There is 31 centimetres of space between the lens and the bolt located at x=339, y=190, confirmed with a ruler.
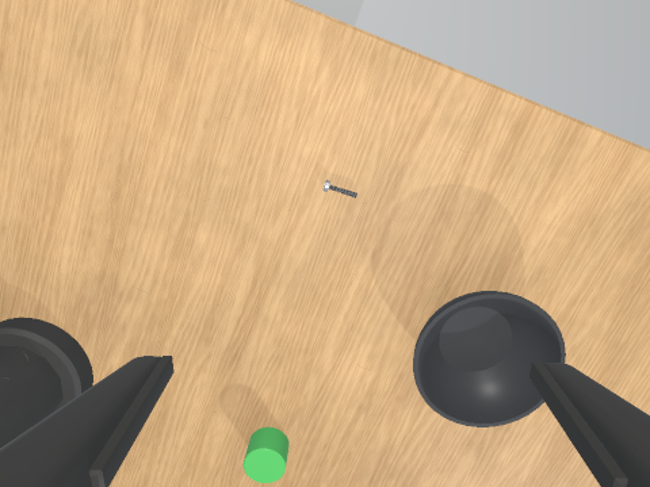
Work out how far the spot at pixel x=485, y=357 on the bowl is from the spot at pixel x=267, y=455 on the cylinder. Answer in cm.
18
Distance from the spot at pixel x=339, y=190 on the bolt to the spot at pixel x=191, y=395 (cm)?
20
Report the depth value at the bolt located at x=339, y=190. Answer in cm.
31
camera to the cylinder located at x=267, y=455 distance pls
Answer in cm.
35
